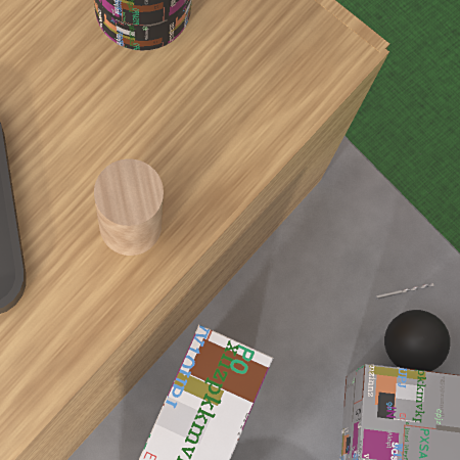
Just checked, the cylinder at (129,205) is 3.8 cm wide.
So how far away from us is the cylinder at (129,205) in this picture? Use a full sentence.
The distance from the camera to the cylinder at (129,205) is 63.7 cm.
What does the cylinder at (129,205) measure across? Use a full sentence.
Width-wise, the cylinder at (129,205) comes in at 3.8 cm.
